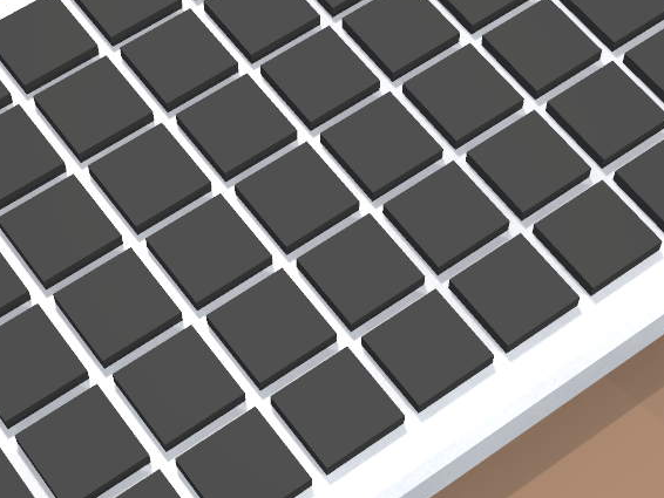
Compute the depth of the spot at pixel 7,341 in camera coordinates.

30 centimetres

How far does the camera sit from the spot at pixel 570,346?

30 centimetres

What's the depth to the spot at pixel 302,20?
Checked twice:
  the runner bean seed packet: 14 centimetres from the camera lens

33 centimetres

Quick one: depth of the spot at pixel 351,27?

33 centimetres

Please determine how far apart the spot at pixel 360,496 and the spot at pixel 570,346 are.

5 centimetres

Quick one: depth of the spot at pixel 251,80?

32 centimetres

